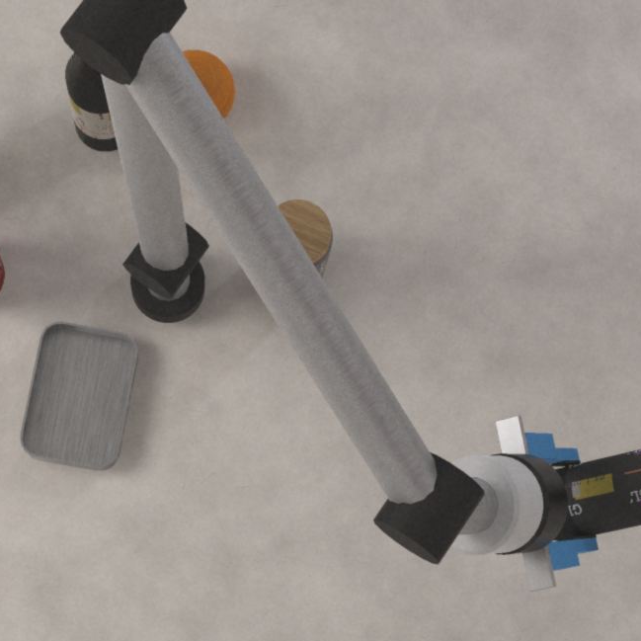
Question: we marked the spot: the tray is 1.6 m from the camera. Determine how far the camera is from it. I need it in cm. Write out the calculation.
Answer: Distance = 160.0 cm, as given
Answer: 160.0 cm
